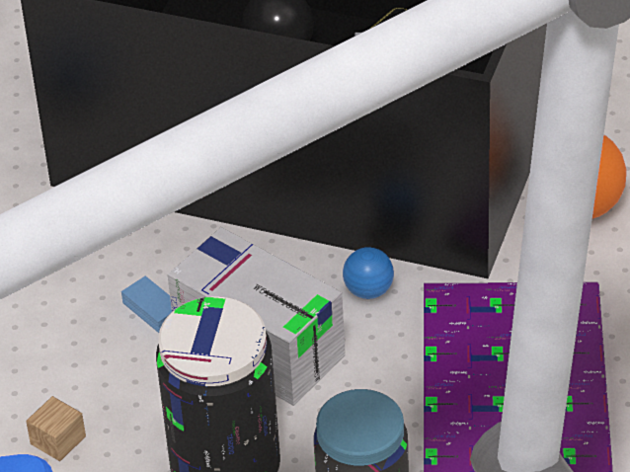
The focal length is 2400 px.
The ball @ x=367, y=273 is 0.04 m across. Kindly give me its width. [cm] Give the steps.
Actual span = 4.0 cm (as stated)
Answer: 4.0 cm
